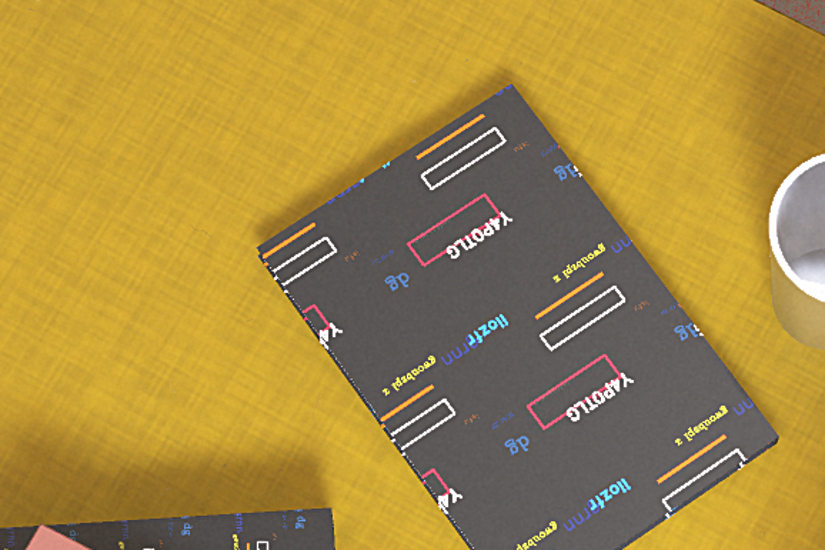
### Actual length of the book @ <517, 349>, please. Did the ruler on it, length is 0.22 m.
0.22 m

